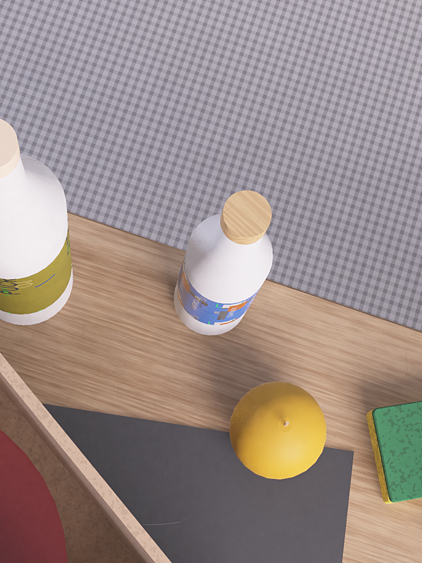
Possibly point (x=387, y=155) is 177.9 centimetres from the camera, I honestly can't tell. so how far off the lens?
162.8 centimetres
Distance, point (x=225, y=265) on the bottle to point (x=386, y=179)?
93.4 centimetres
